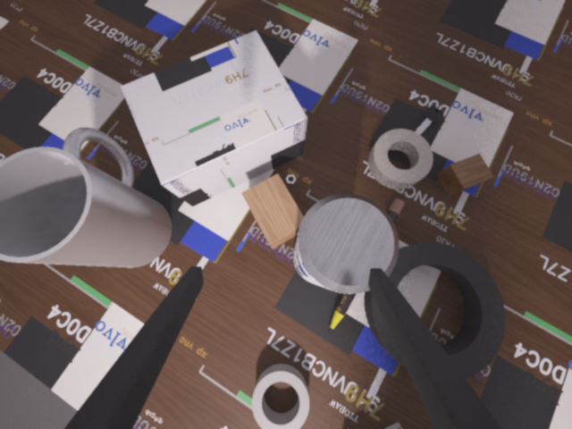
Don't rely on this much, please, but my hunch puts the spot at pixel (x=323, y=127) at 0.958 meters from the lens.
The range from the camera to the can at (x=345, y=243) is 0.133 meters.
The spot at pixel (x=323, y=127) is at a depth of 0.297 meters.
